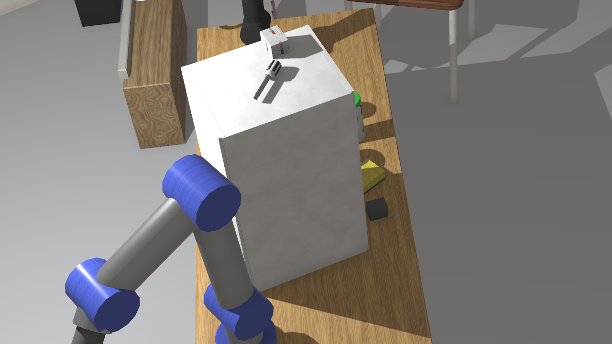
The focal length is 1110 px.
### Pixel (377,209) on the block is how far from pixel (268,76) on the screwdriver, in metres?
Approximately 0.54 meters

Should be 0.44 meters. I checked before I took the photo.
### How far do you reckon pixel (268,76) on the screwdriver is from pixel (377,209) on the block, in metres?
0.44 meters

